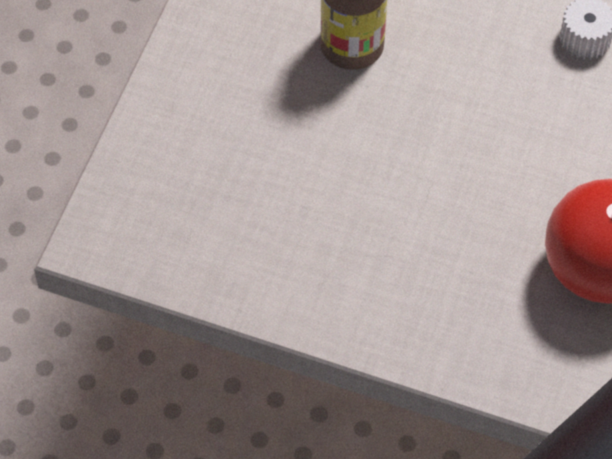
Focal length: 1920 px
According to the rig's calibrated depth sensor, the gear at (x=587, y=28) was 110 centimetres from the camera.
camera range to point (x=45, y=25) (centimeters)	191
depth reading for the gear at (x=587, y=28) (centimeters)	110
